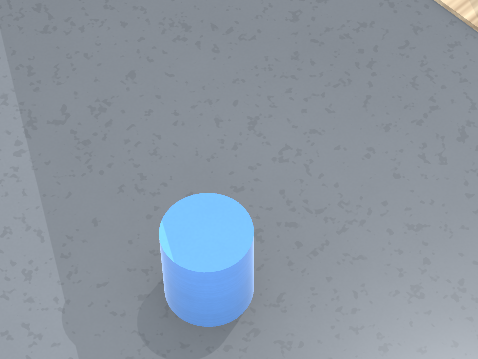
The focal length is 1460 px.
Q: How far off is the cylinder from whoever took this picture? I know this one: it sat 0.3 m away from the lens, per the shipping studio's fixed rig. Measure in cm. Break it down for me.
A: Distance from the camera ≈ 30.0 cm, as given
Answer: 30.0 cm
